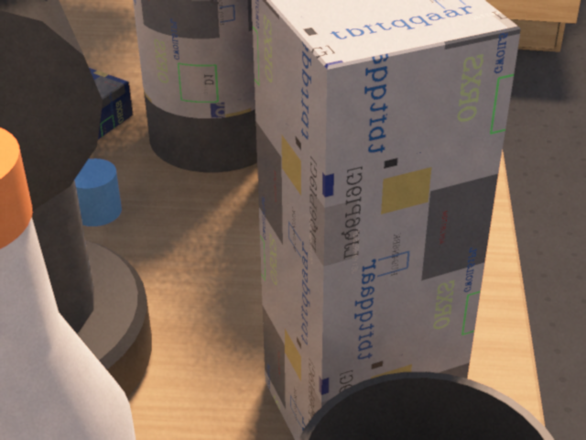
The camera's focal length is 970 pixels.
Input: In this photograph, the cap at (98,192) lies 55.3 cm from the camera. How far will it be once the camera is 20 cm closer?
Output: 35.3 cm
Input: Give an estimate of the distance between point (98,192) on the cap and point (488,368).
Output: about 23.7 cm
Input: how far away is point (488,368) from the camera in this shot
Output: about 47.7 cm
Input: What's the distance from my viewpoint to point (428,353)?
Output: about 39.6 cm
